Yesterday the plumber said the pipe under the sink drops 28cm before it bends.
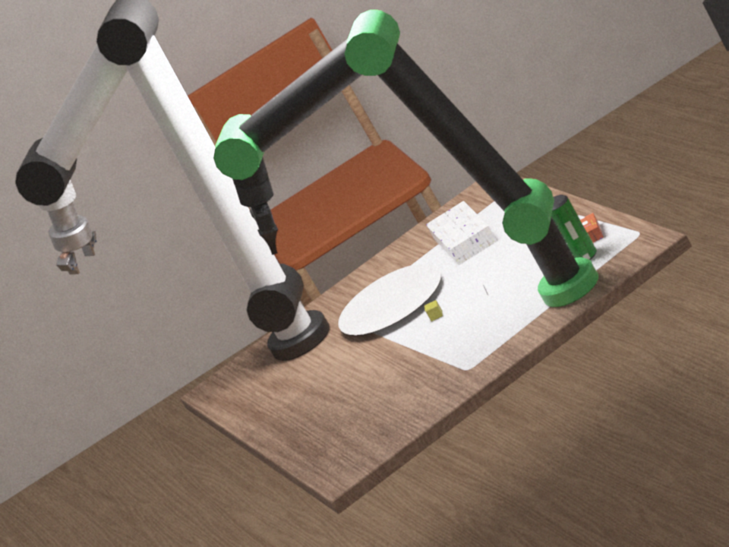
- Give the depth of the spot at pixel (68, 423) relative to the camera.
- 764cm
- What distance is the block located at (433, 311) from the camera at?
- 530cm
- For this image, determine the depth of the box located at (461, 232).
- 549cm
